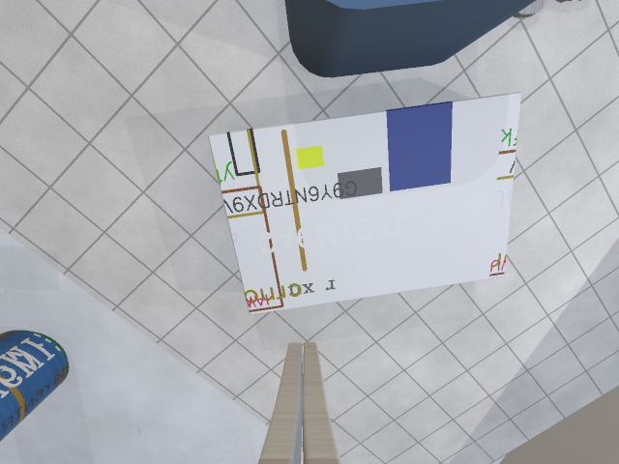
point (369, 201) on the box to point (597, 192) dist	16.9 cm
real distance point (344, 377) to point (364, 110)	19.8 cm
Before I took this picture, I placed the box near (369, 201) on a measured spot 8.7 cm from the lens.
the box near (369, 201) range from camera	8.7 cm
